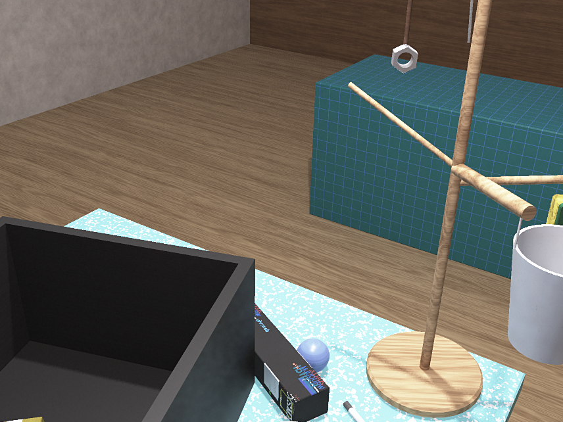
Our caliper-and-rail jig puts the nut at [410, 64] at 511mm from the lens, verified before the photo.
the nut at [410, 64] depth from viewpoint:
511mm
